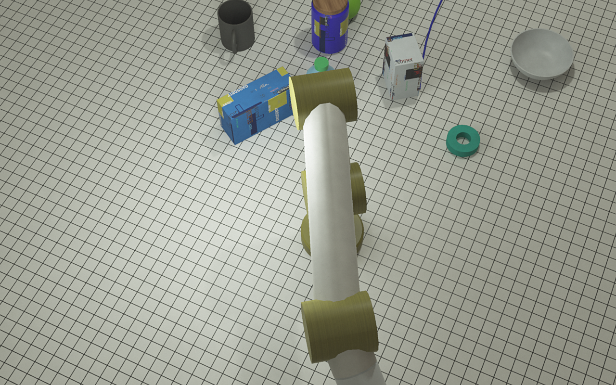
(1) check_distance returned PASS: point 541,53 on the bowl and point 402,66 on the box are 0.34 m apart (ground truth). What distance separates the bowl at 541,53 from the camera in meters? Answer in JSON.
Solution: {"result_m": 1.8}
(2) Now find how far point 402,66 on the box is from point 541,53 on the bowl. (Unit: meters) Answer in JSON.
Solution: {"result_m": 0.34}
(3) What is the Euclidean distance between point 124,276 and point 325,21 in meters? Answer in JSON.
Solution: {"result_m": 0.63}
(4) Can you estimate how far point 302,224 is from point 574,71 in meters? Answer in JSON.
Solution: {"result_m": 0.67}
